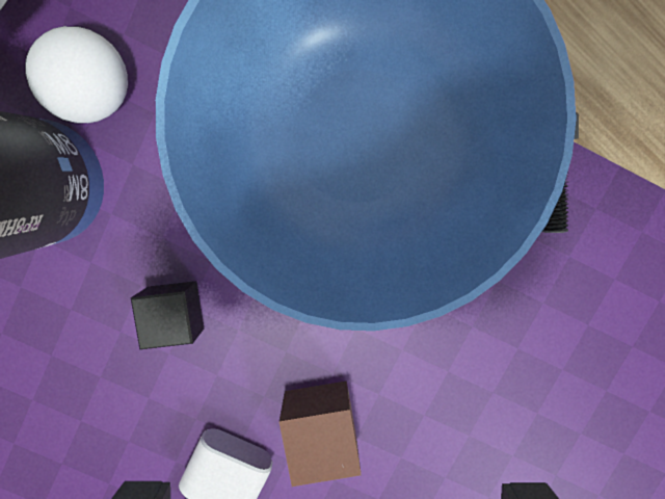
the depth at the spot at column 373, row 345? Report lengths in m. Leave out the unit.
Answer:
0.248
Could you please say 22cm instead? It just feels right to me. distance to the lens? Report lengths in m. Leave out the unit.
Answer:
0.248
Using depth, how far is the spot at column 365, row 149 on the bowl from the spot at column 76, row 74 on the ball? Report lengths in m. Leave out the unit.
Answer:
0.118
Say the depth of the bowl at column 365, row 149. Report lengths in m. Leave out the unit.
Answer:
0.23
